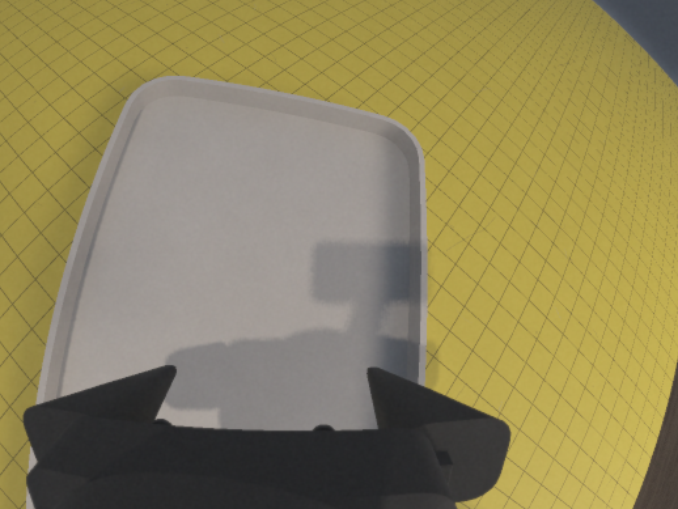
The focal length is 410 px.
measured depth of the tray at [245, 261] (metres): 0.217
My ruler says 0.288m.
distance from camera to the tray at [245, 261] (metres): 0.288
